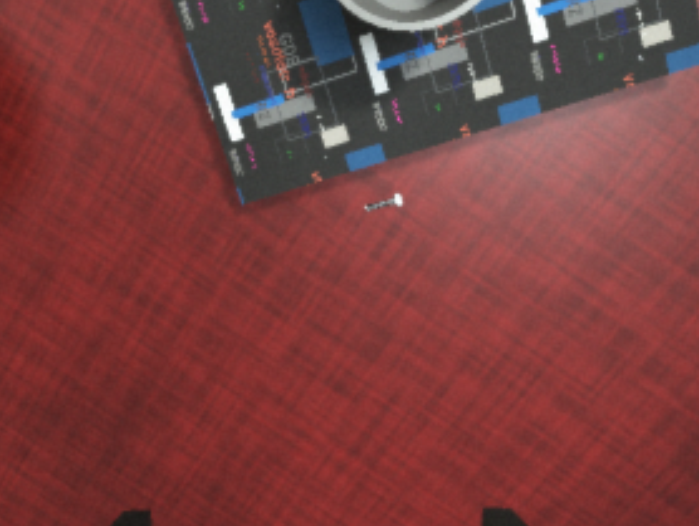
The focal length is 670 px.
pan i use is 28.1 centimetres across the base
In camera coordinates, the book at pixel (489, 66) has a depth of 33.6 centimetres.
